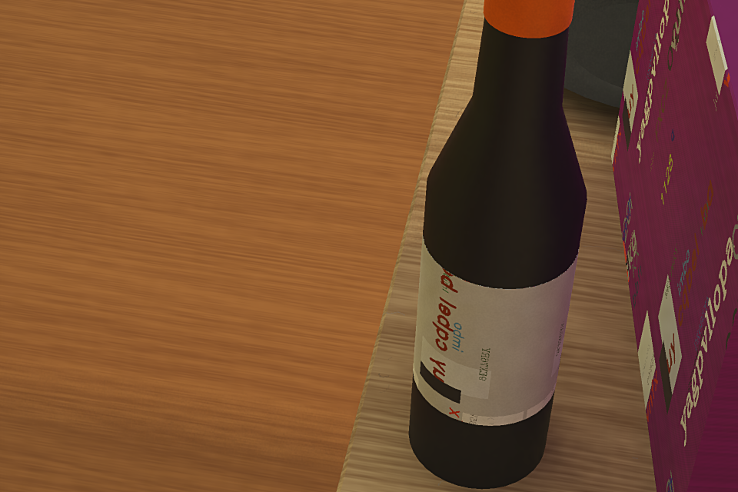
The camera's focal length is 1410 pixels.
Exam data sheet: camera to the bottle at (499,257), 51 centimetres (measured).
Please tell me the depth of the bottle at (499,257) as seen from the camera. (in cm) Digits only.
51
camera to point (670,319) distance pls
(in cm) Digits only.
58.6
